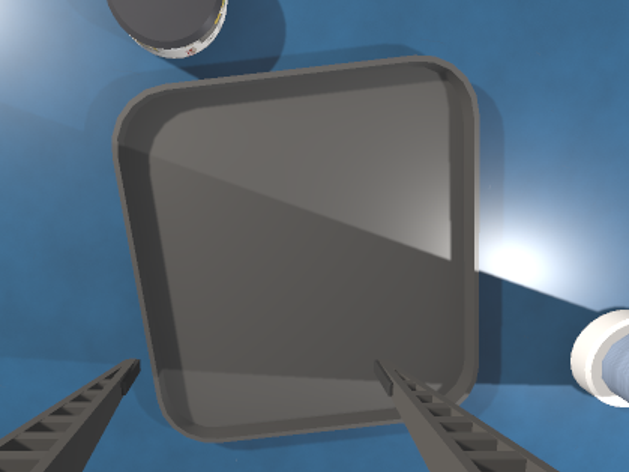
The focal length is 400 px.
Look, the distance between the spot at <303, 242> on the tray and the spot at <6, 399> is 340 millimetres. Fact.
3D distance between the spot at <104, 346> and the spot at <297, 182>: 248 millimetres
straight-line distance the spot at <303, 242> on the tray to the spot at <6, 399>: 340 millimetres
